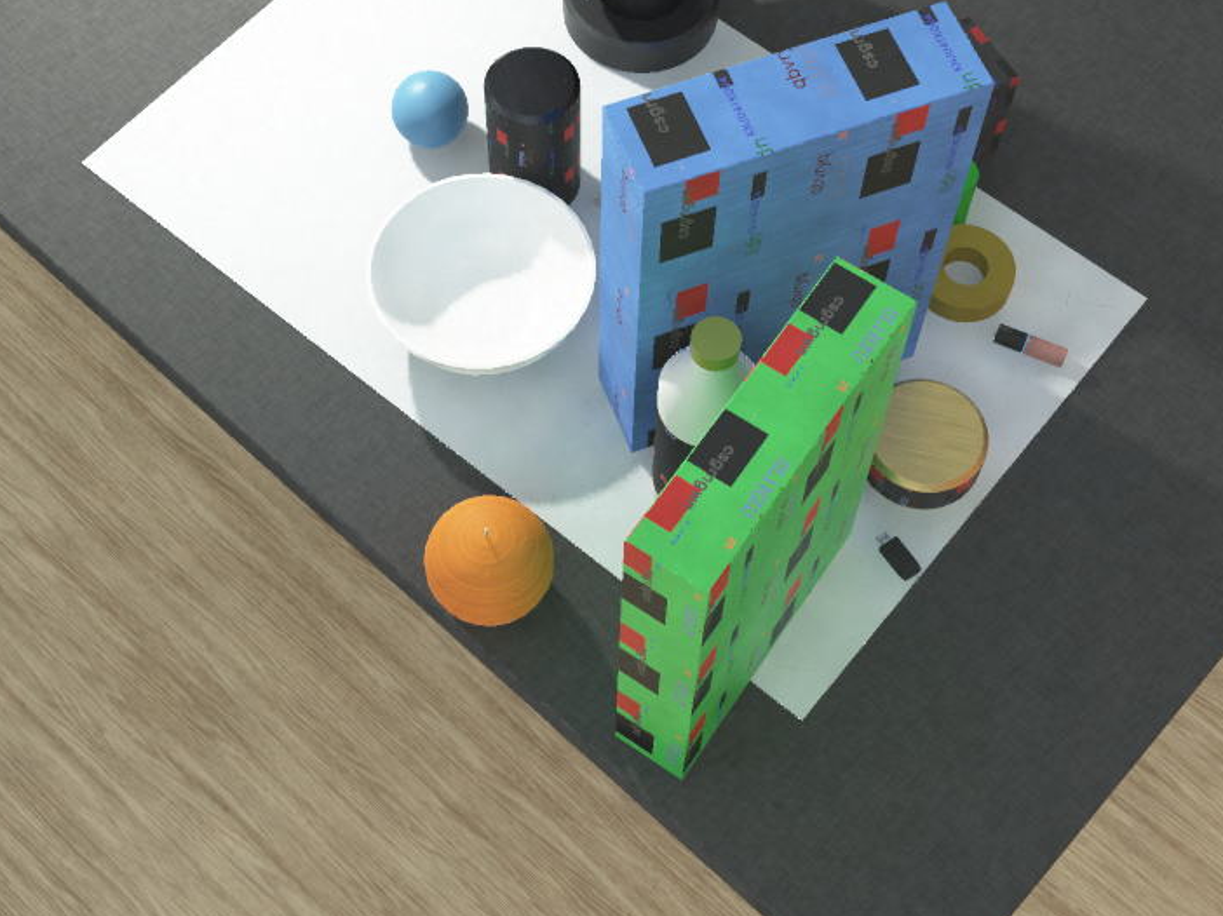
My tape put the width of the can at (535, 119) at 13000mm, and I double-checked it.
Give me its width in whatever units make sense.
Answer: I think there's been a mix-up: it looks like 63mm, not 13000mm.
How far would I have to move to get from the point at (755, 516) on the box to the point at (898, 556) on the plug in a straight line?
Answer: 336mm
